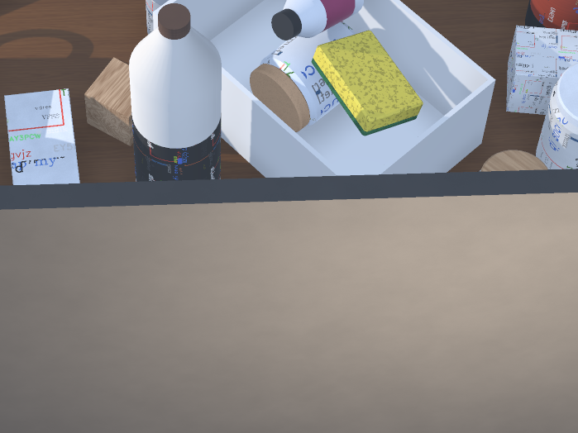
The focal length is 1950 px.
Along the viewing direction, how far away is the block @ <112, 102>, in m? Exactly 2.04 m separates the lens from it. 2.04 m
